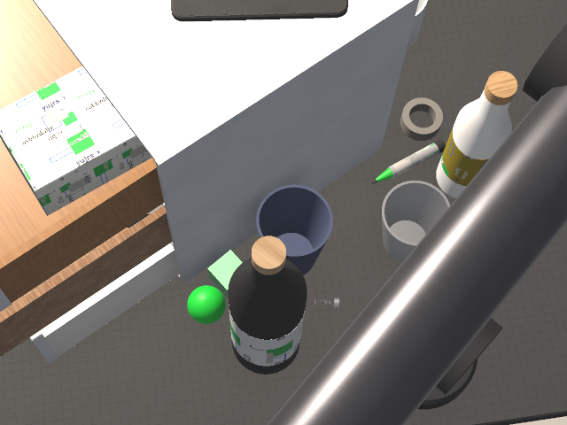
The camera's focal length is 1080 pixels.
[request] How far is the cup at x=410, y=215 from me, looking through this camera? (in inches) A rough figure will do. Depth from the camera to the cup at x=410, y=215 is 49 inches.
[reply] 49
